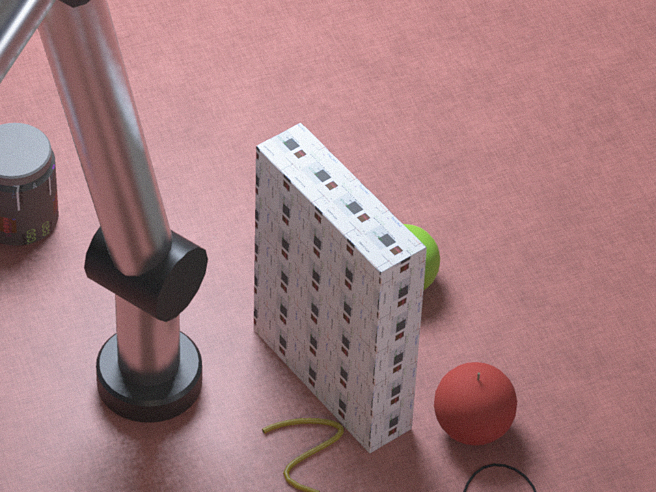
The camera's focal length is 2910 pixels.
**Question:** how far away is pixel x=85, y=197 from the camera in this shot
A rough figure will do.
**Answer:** Estimated at 316 centimeters.

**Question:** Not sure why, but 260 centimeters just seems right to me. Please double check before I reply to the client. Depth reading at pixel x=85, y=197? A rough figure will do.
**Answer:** About 316 centimeters.

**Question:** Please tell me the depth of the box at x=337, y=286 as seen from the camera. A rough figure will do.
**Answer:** The camera is 283 centimeters from the box at x=337, y=286.

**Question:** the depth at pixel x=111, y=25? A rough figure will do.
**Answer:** That's 251 centimeters.

